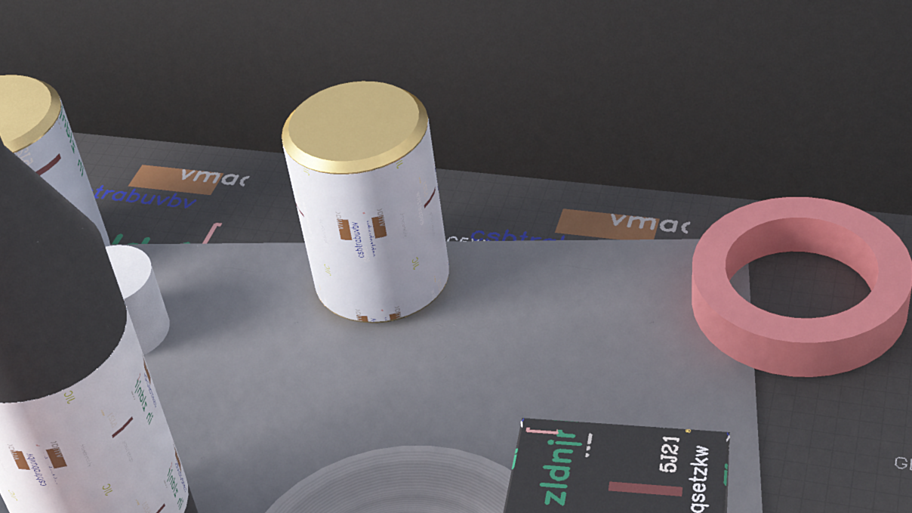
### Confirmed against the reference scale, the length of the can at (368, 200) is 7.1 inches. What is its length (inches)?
7.1 inches

